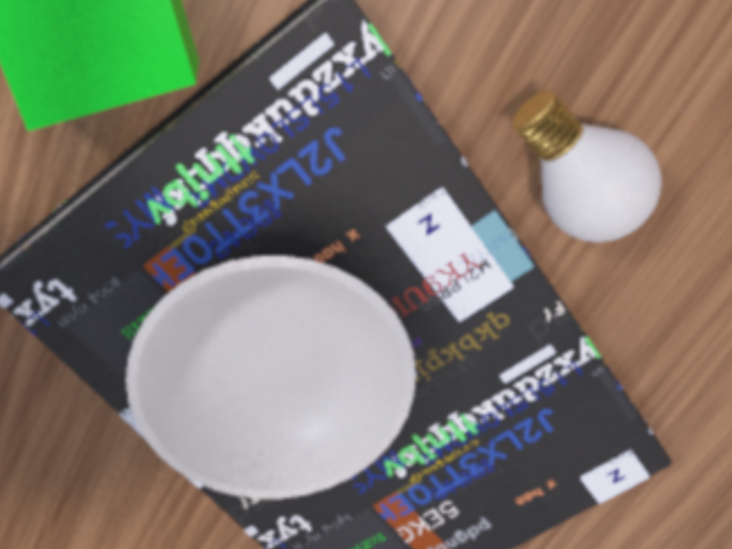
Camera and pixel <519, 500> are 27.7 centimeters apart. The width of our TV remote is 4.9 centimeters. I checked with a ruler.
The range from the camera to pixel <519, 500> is 27.7 centimeters.
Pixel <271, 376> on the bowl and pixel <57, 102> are 9.1 centimeters apart.
